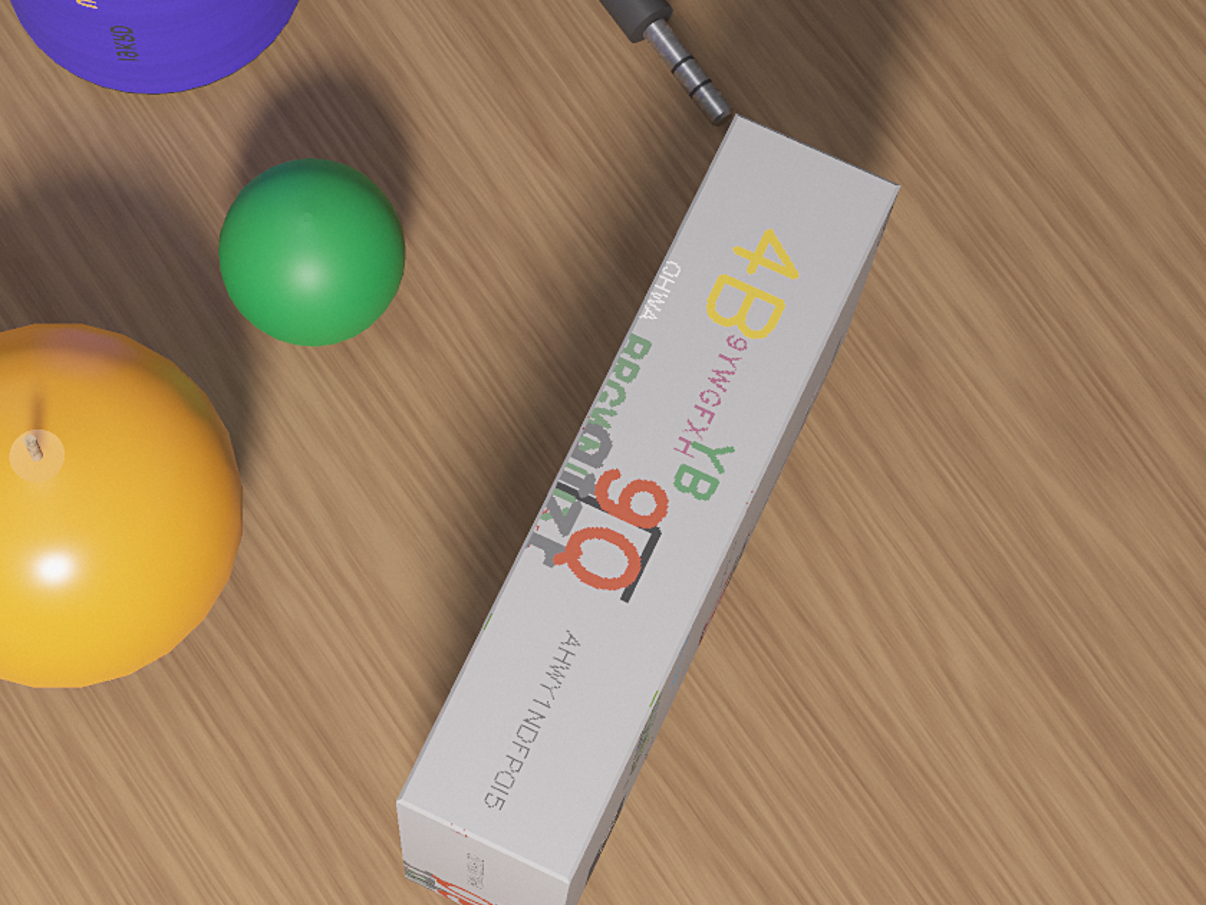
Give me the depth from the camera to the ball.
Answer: 25.6 inches
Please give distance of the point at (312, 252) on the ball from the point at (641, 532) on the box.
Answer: 4.6 inches
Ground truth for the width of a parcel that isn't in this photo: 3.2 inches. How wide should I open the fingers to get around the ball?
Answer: 1.6 inches
